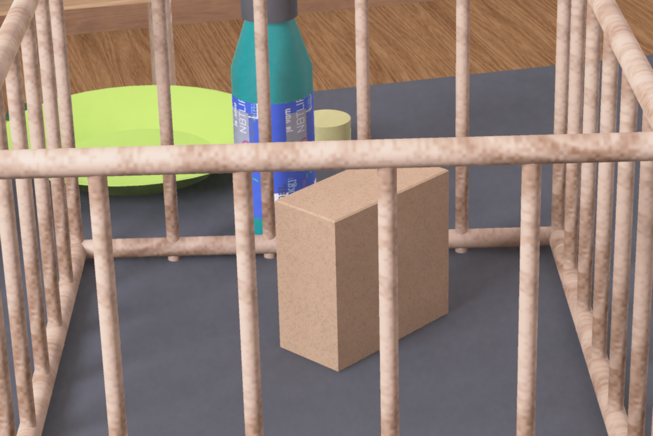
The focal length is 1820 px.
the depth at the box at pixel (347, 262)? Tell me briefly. Maybe 84 centimetres.
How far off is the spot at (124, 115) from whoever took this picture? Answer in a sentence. Its depth is about 115.4 centimetres.
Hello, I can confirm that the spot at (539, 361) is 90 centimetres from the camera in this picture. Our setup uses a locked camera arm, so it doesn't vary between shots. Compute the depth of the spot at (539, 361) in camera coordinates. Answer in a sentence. That's 90 centimetres.
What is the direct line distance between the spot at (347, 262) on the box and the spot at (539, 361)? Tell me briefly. Straight line: 11 centimetres.
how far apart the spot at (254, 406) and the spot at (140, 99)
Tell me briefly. 53.6 centimetres
